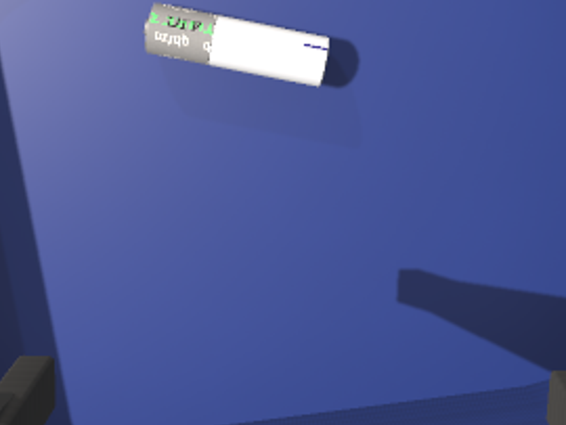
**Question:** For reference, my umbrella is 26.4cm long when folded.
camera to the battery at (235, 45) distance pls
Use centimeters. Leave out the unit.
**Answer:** 22.5

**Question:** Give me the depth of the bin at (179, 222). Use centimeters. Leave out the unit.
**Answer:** 25.4

